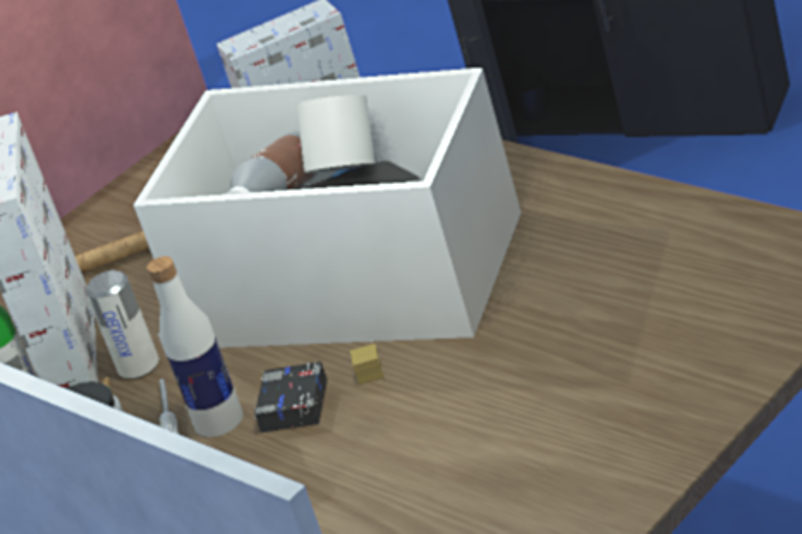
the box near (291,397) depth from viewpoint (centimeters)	253
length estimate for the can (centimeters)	14
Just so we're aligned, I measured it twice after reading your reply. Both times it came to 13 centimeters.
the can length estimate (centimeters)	13
